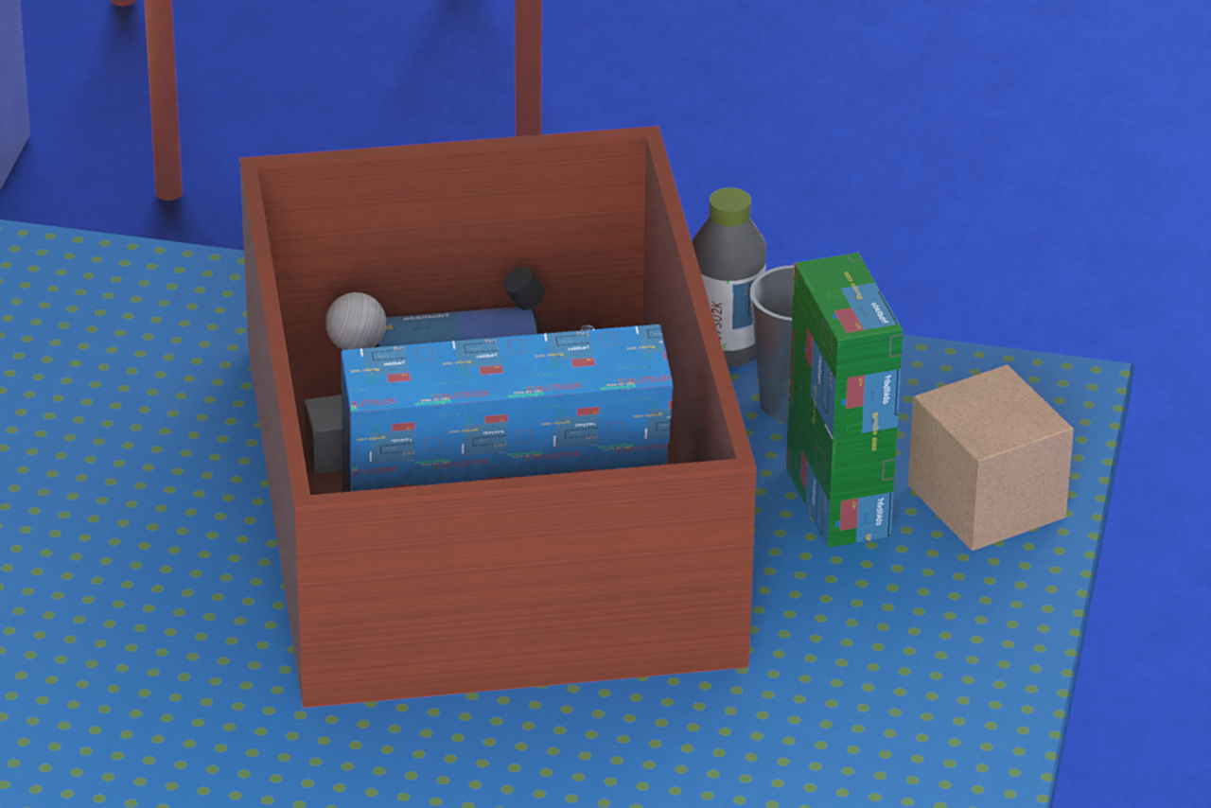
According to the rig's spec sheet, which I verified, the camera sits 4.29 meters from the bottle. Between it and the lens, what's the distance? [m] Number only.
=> 4.29
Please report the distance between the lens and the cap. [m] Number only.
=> 4.26
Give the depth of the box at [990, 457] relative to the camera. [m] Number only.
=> 4.09
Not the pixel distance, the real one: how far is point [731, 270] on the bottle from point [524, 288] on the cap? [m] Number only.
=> 0.19
